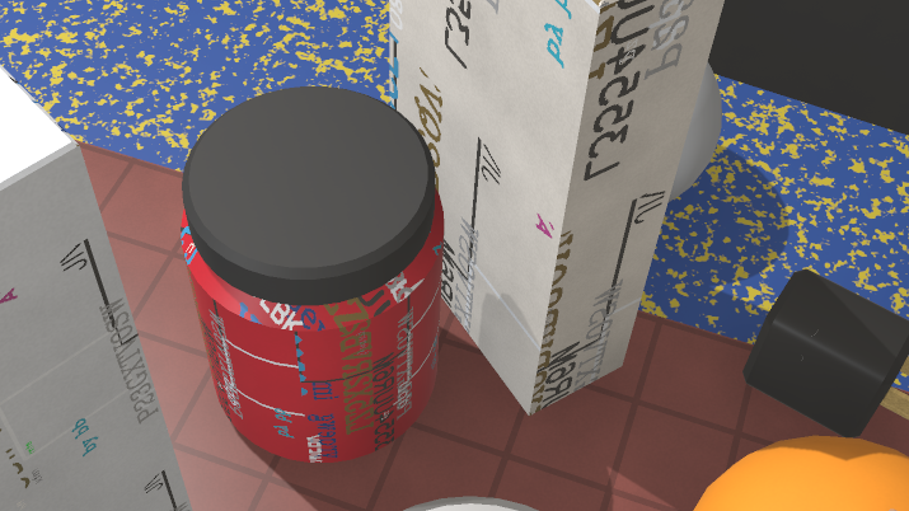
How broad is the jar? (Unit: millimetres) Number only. 65
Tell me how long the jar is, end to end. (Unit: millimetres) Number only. 110
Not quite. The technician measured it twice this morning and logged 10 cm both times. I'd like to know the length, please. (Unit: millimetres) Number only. 100
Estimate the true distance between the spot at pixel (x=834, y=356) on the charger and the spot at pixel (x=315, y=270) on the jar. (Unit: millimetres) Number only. 143
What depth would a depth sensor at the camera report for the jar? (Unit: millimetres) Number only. 264
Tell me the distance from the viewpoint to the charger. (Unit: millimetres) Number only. 318
